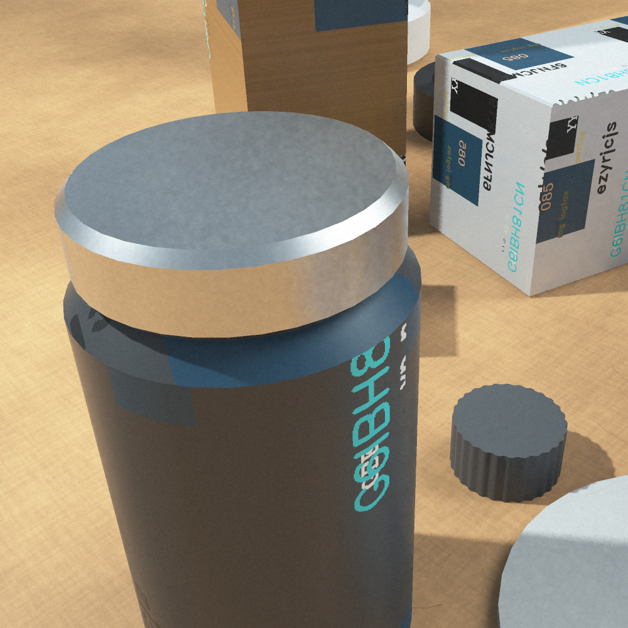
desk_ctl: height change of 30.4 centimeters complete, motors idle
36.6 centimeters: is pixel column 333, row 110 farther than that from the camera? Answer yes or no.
no
